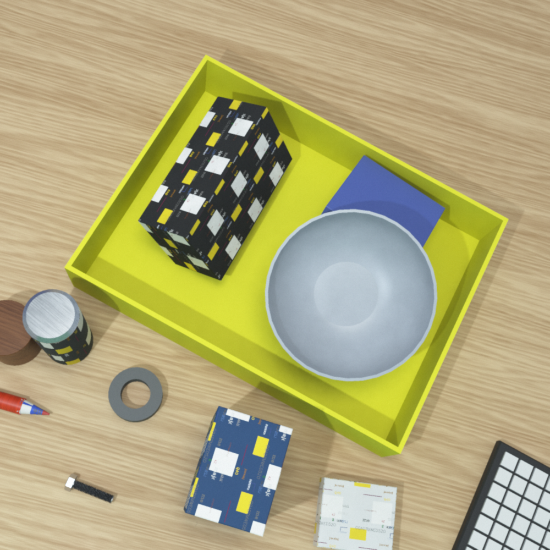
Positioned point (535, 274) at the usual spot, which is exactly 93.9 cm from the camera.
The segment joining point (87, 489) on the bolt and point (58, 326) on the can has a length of 19.3 cm.
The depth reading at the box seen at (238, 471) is 67.2 cm.
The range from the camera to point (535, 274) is 93.9 cm.
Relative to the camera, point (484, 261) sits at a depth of 85.3 cm.
